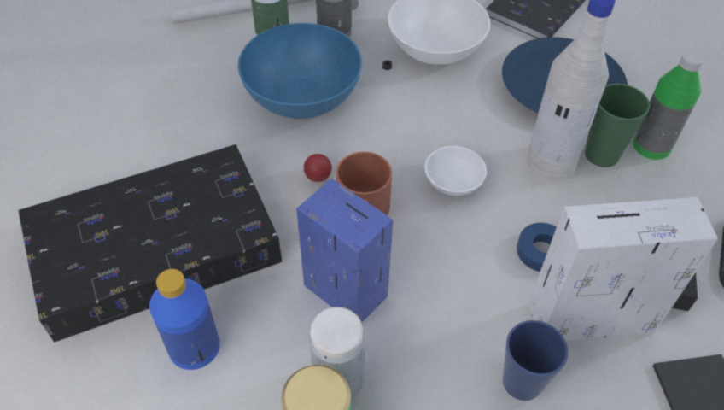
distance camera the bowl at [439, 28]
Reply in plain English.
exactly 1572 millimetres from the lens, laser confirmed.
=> It's 1572 millimetres away.
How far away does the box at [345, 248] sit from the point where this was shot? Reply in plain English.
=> It's 990 millimetres away.
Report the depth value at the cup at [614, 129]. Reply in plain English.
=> The camera is 1250 millimetres from the cup at [614, 129].
